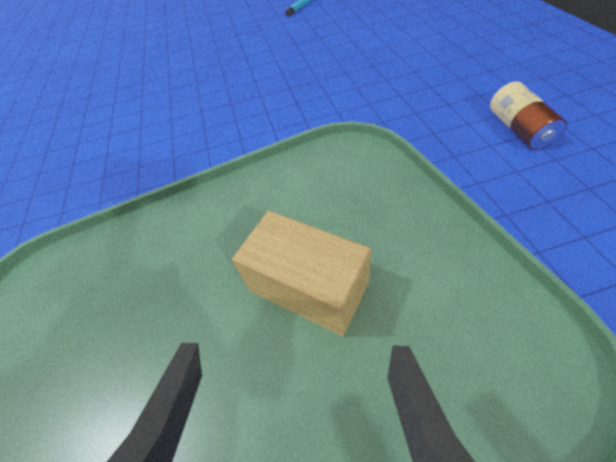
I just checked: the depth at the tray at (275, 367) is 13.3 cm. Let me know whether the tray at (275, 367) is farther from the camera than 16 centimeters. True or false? false
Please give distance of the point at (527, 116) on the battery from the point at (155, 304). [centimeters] 22 centimeters
